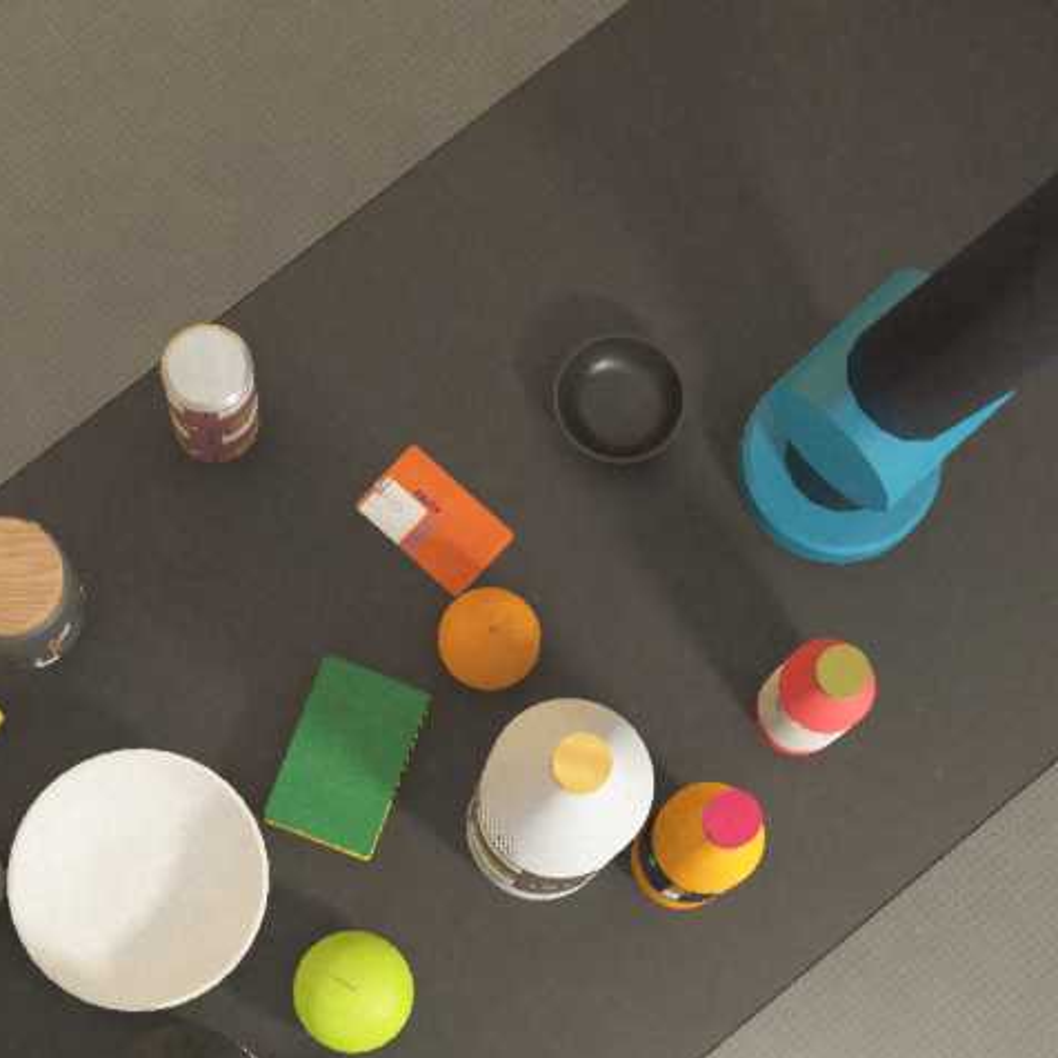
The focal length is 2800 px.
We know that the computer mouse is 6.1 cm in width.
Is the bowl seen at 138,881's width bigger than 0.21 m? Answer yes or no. No.
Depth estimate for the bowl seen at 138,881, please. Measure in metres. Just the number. 1.69
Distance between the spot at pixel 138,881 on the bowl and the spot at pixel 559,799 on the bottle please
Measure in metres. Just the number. 0.36
